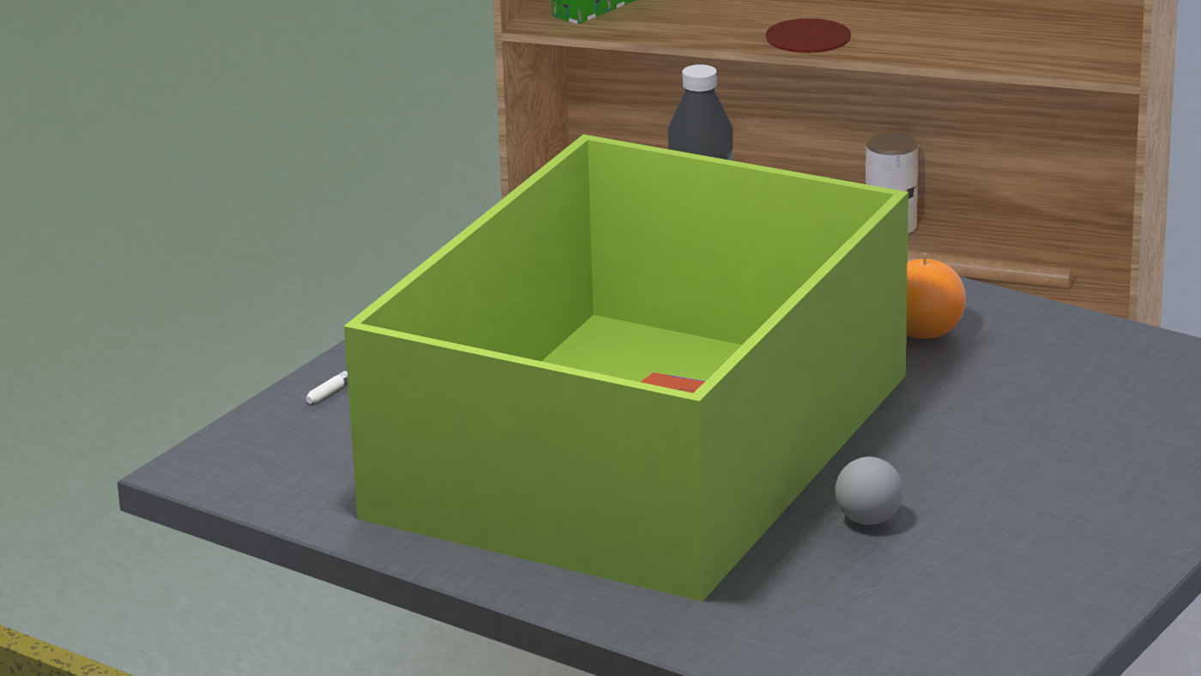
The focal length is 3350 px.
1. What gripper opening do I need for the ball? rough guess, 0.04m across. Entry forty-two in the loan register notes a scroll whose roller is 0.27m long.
0.05m.
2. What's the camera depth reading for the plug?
2.82m.
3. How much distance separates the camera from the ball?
2.57m.
